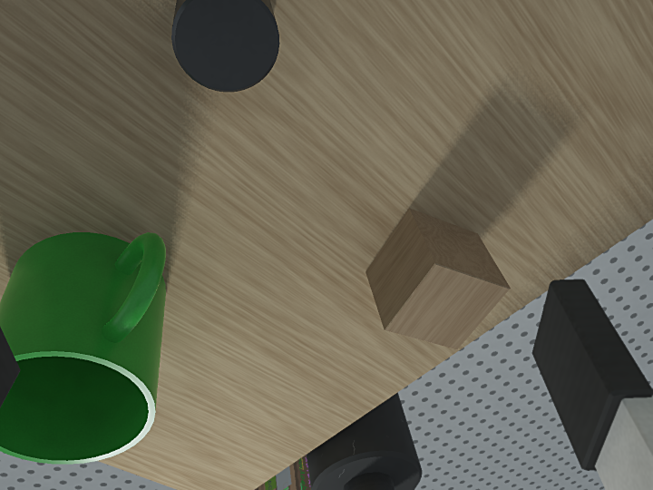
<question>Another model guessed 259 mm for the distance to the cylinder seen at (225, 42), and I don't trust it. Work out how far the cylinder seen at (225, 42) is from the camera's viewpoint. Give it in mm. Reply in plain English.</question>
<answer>The cylinder seen at (225, 42) sits 216 mm from the camera.</answer>
